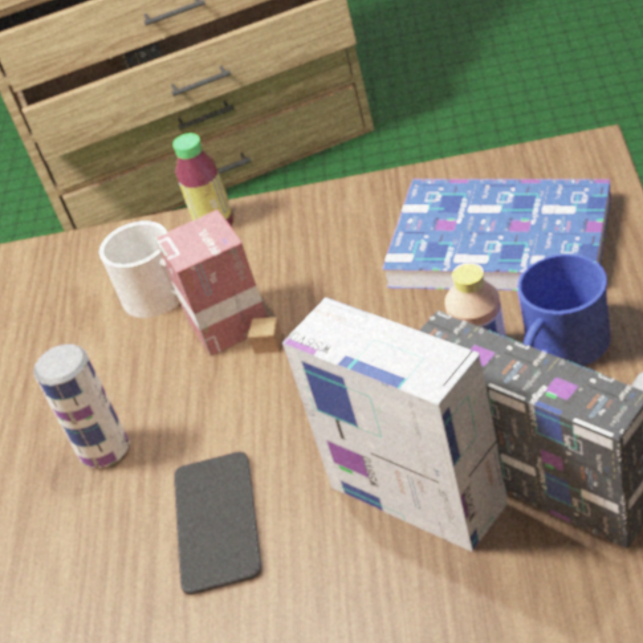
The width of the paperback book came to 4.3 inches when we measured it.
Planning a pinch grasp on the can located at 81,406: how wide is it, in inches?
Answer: 2 inches
